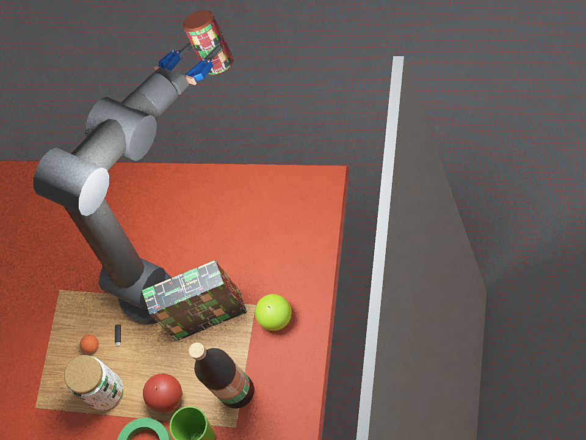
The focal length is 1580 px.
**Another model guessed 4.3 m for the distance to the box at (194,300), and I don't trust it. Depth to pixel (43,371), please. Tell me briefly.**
The depth is 3.41 m.

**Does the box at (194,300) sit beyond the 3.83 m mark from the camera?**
No.

